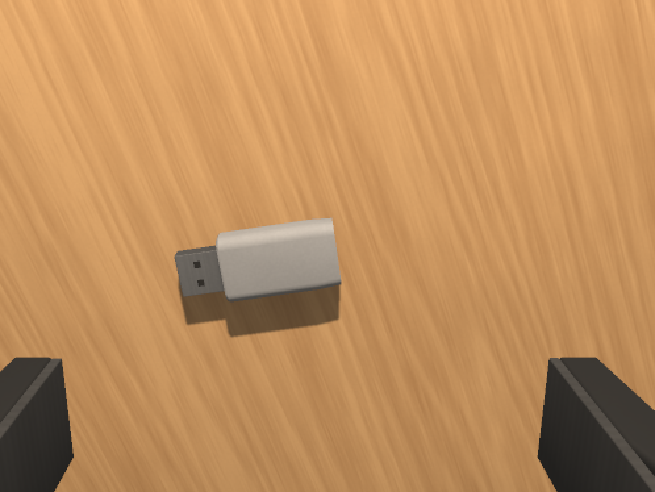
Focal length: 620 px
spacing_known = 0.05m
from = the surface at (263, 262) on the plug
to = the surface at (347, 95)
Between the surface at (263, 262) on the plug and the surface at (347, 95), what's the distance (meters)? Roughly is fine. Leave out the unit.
0.05
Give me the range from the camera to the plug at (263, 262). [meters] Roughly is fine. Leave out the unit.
0.17
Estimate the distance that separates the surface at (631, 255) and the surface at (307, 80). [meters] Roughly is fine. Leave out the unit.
0.11
